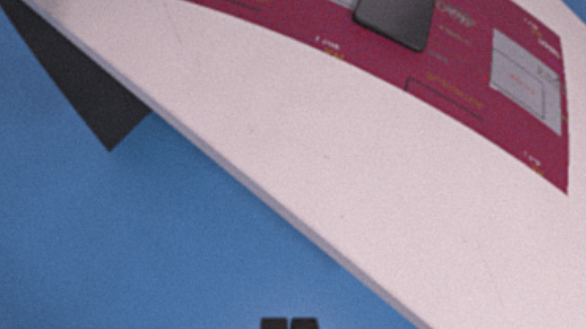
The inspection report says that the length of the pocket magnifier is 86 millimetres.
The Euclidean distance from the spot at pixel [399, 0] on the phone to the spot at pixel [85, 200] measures 997 millimetres.
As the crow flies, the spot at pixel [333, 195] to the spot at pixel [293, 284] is 774 millimetres.
